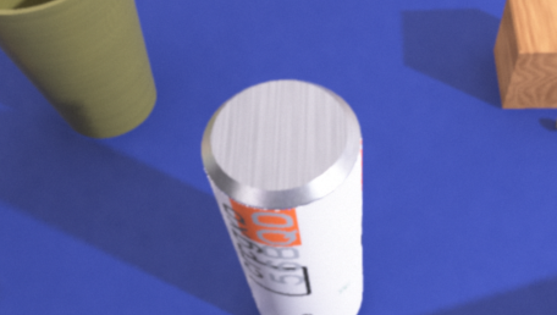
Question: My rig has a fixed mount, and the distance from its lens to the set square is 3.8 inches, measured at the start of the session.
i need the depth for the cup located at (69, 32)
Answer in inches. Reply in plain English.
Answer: About 12.1 inches.

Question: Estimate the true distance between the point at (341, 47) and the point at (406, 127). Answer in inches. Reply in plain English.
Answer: It's about 3.1 inches.

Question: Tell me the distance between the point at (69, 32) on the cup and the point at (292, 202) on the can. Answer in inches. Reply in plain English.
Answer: roughly 6.9 inches

